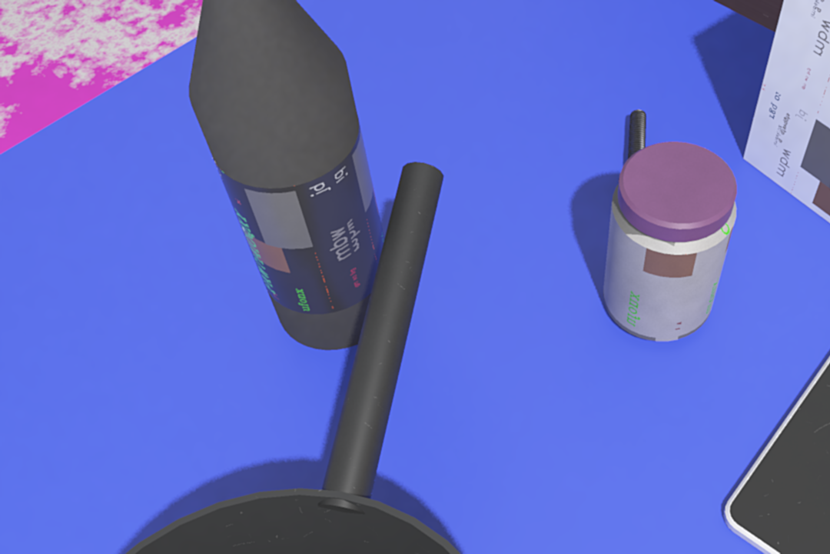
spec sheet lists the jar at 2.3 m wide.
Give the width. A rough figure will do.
2.3 m can't be right. It looks like about 0.06 m.
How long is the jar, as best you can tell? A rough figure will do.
~0.12 m.
